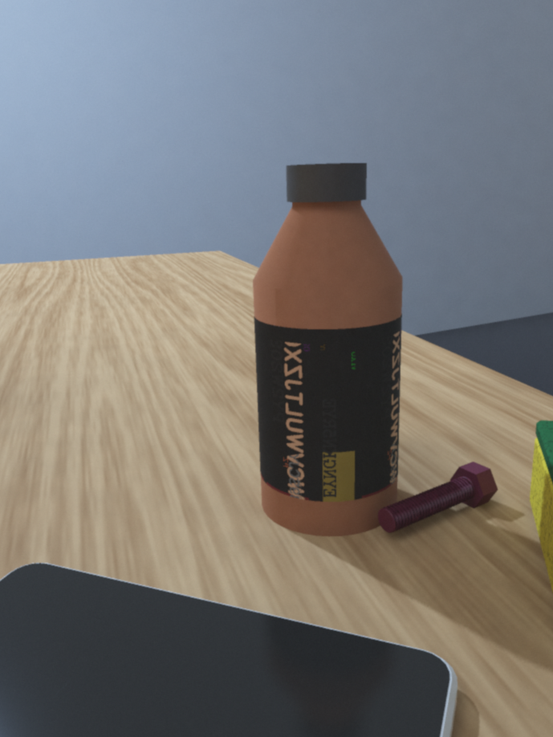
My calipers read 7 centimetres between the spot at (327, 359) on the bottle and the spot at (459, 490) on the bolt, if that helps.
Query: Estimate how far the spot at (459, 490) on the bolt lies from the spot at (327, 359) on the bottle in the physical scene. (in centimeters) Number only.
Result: 7
